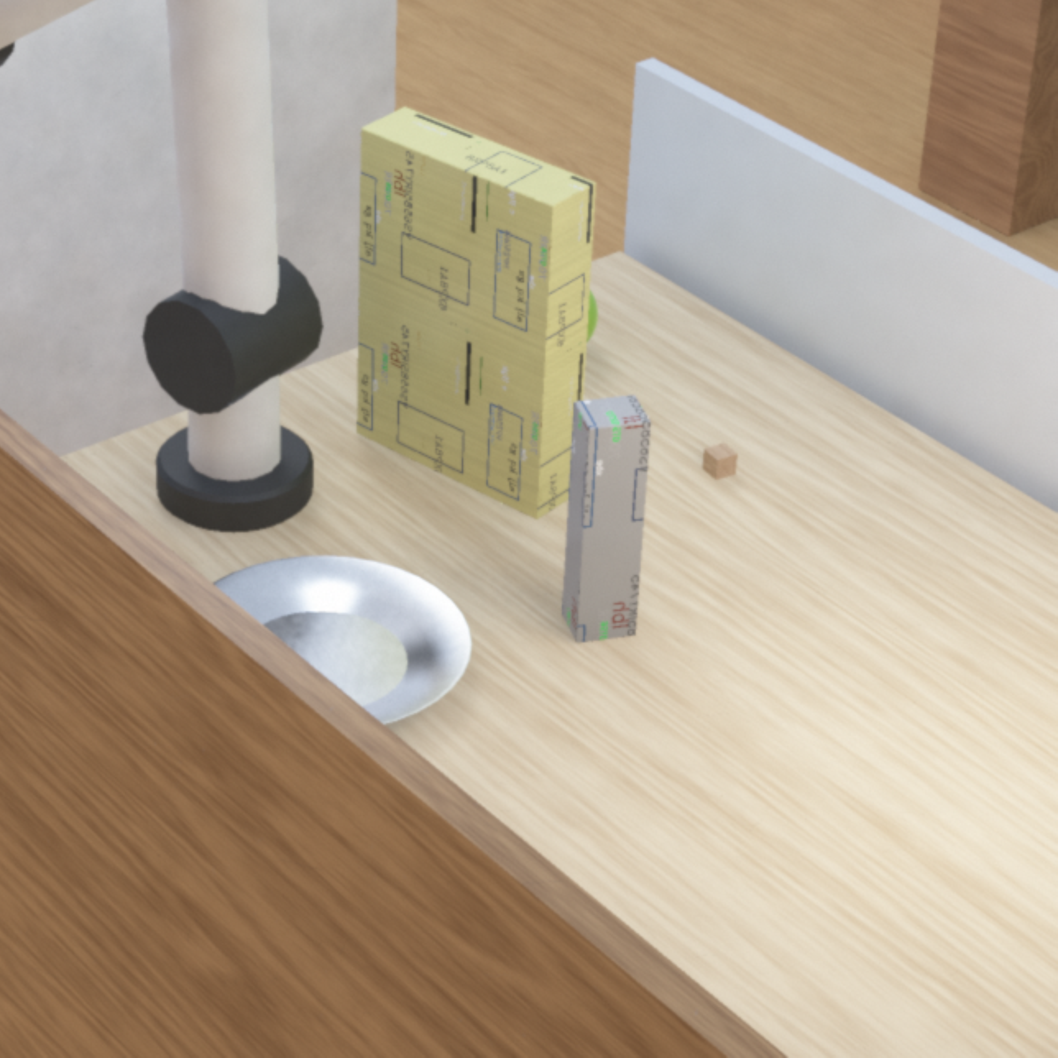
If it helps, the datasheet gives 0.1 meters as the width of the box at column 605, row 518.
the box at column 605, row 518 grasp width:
0.1 meters
